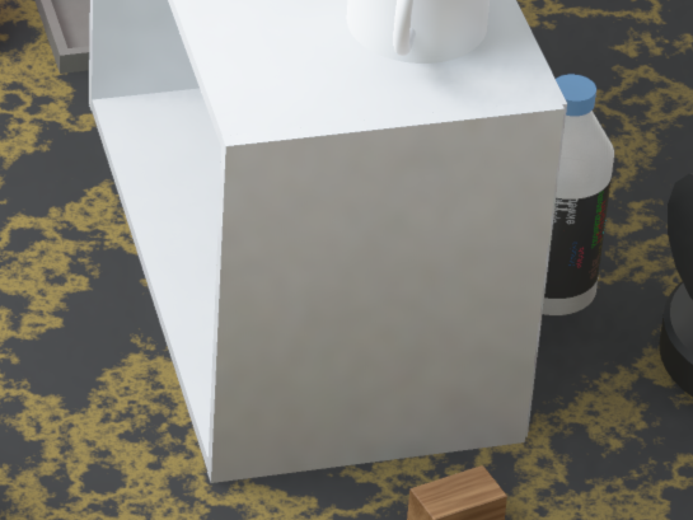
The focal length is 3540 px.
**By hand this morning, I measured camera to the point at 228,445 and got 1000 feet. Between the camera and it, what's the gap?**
It looks closer to 7.6 feet, so I'd double-check that 1000 feet.

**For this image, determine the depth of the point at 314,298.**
approx. 7.4 feet

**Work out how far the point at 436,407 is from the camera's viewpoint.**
approx. 7.7 feet

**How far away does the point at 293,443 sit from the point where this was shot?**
approx. 7.6 feet

